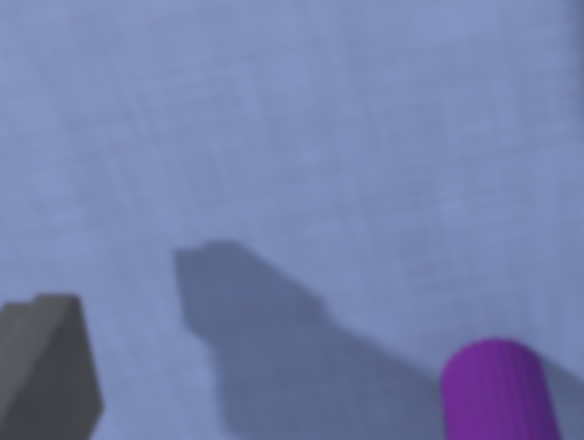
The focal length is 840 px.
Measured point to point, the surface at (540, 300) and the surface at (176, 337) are 5.5 cm apart.
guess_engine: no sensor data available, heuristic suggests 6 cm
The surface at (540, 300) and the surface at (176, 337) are 5.5 cm apart.
